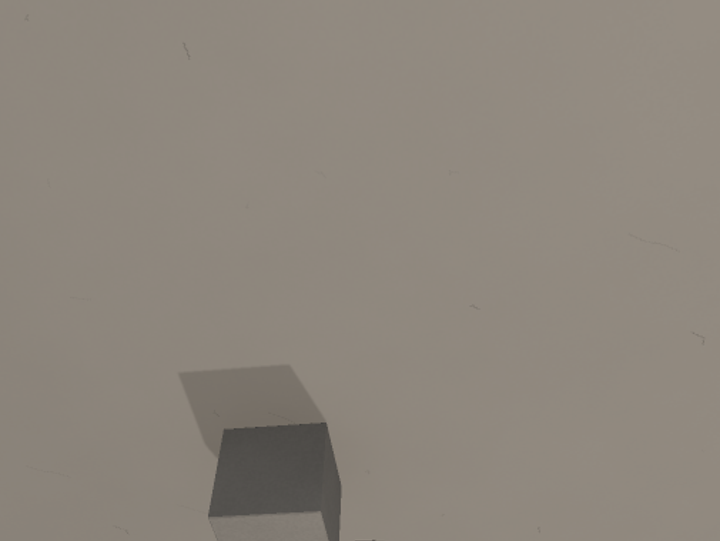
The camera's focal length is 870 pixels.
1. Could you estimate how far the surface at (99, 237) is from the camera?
180 mm
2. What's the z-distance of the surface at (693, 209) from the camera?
173 mm
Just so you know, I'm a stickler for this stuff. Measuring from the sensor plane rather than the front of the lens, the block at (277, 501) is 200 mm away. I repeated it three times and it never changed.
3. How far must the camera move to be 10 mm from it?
190 mm
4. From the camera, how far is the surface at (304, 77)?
156 mm
